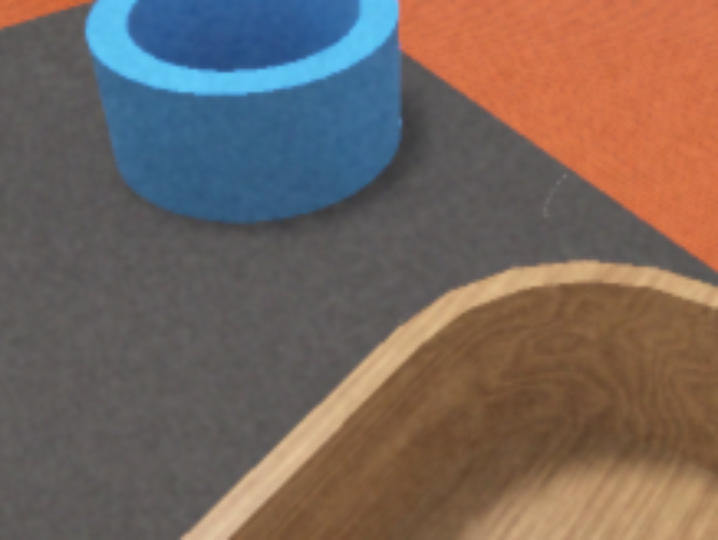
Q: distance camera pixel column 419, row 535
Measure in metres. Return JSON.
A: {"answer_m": 0.24}
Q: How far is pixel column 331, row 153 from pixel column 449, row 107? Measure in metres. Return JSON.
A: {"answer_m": 0.07}
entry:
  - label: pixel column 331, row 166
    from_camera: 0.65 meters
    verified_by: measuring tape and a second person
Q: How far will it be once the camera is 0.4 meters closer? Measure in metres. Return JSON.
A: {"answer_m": 0.25}
